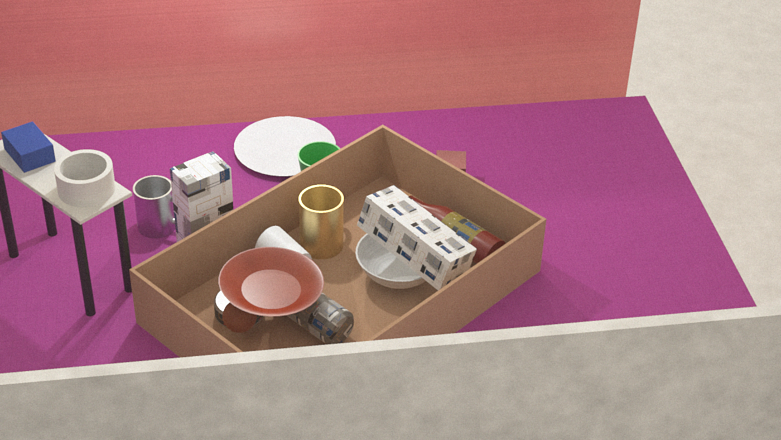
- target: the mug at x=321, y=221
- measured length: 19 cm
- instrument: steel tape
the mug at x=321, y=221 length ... 19 cm
